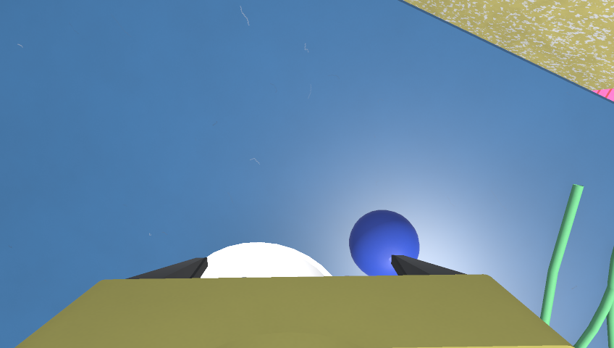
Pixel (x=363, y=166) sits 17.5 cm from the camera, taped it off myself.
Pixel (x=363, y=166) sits 17.5 cm from the camera.
